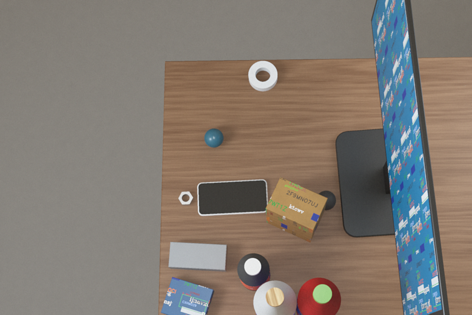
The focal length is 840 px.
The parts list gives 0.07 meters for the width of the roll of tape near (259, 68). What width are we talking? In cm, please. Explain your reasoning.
Actual size ~ 7.0 cm (from the question)
Answer: 7.0 cm
